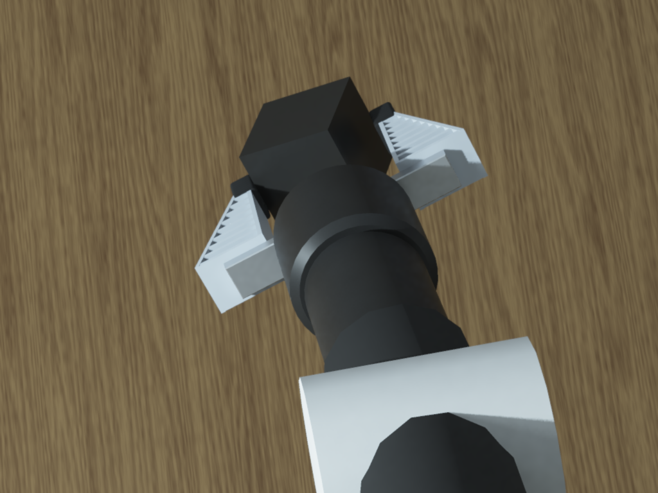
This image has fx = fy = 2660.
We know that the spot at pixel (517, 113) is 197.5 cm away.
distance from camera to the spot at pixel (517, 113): 197.5 cm
